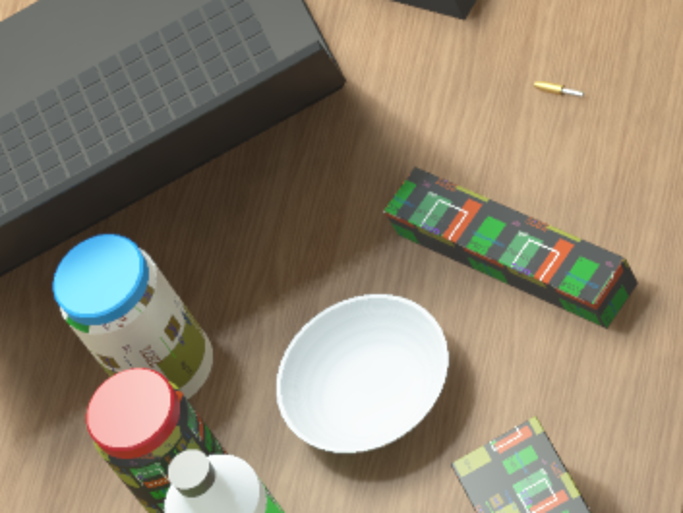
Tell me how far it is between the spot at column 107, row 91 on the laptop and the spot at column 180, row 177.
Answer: 0.11 metres
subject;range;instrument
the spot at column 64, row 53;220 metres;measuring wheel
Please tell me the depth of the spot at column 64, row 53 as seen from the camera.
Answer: That 220 metres doesn't fit this picture. I'd estimate 2.62 metres.
